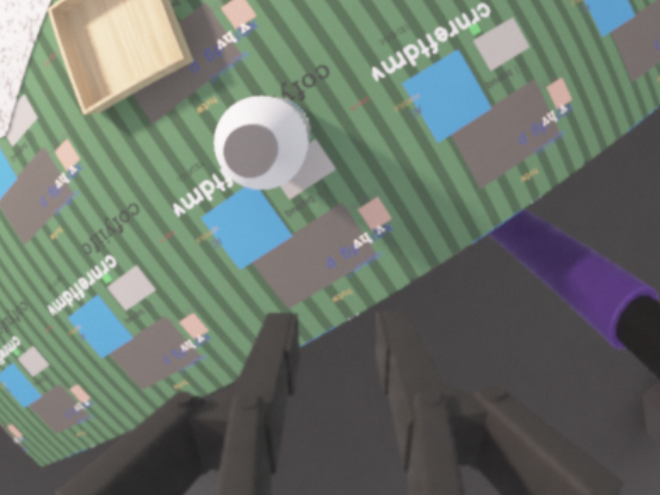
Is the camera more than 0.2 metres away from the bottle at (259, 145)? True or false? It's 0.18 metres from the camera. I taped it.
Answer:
false
